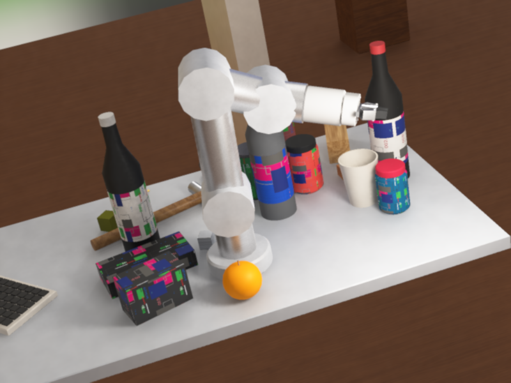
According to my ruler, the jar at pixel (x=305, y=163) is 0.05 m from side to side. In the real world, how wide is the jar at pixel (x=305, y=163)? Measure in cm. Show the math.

True size = 5.0 cm, as given
So the width is 5.0 cm.
